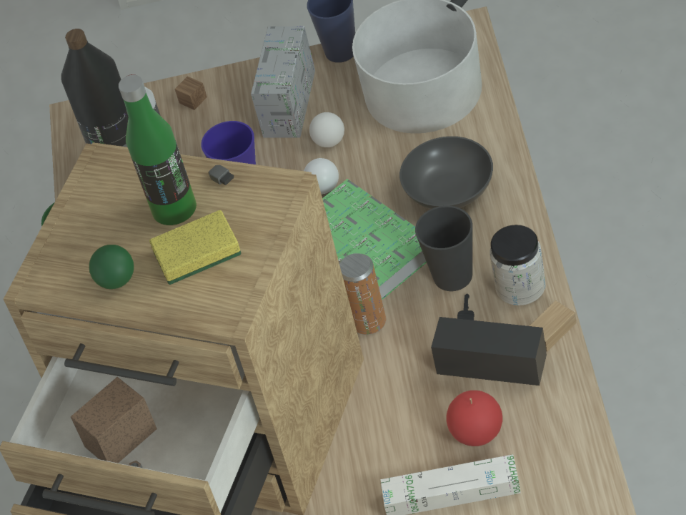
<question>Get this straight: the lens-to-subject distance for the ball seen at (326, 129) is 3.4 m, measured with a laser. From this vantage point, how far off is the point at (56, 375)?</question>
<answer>2.83 m</answer>
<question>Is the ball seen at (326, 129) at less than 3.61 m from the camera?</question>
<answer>yep</answer>
